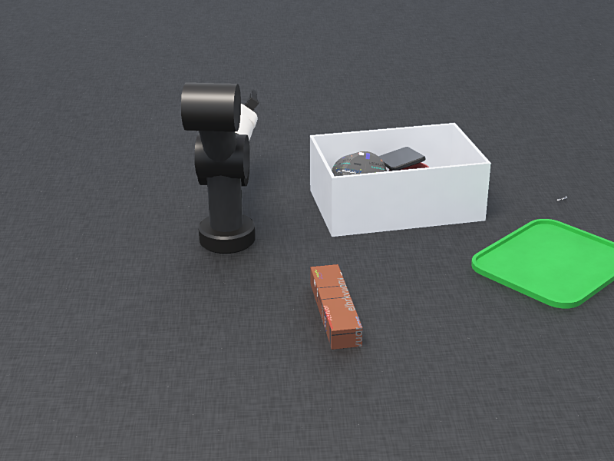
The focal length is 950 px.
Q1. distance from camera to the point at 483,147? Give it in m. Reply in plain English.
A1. Measured from the camera, the point at 483,147 is 2.11 metres away.

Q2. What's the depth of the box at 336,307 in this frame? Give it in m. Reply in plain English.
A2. The range from the camera to the box at 336,307 is 1.48 metres.

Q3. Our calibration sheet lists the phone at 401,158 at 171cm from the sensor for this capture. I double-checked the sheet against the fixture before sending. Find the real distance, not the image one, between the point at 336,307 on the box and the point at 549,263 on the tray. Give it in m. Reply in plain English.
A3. The point at 336,307 on the box and the point at 549,263 on the tray are 0.4 metres apart.

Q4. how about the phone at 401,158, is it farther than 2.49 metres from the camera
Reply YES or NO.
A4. NO

